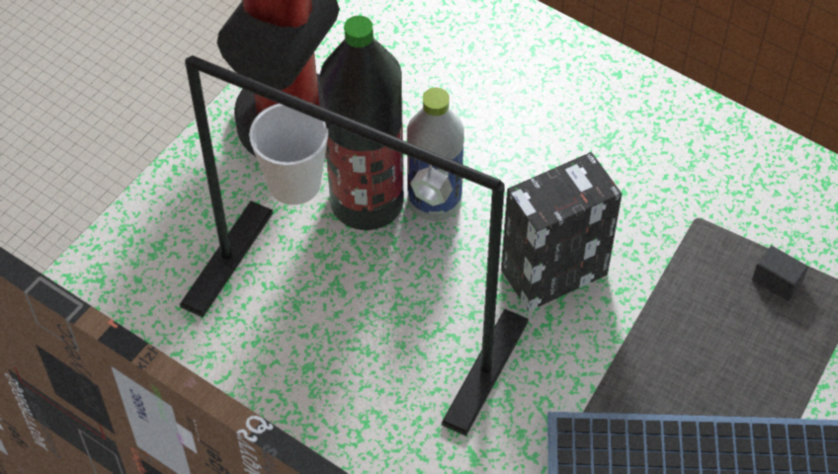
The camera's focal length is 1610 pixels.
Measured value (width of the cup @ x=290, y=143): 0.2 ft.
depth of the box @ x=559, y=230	5.1 ft
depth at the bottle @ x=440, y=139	5.3 ft
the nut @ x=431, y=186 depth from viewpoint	4.5 ft
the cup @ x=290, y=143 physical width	0.2 ft
